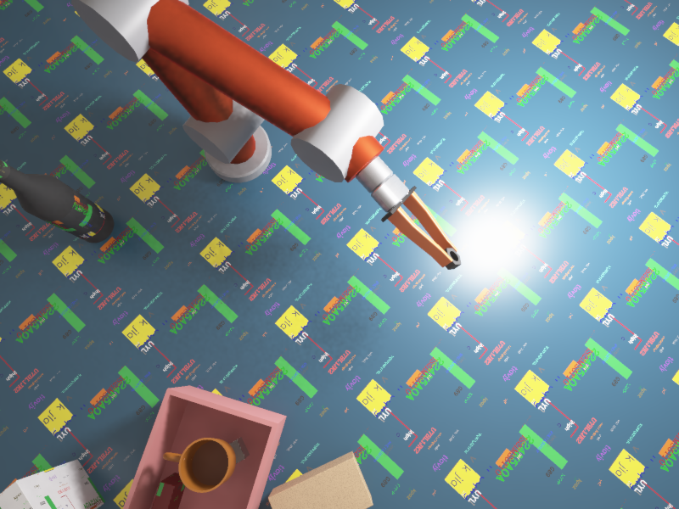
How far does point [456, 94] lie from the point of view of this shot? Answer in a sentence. Point [456, 94] has a depth from the camera of 41.6 inches.
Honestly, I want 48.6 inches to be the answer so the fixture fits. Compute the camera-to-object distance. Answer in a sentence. The distance from the camera to point [456, 94] is 41.6 inches.
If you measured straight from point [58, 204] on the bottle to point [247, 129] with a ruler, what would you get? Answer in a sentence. The straight-line distance between point [58, 204] on the bottle and point [247, 129] is 14 inches.
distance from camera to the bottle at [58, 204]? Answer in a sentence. The depth of the bottle at [58, 204] is 31.6 inches.
